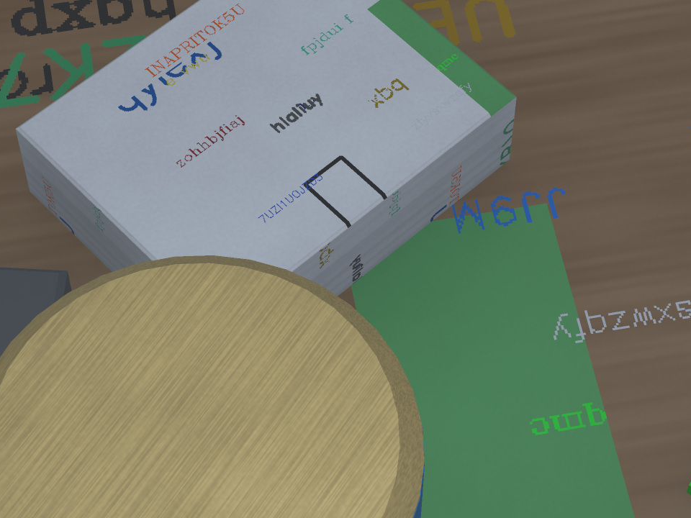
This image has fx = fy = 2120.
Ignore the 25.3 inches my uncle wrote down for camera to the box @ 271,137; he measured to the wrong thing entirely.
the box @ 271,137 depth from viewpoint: 18.5 inches
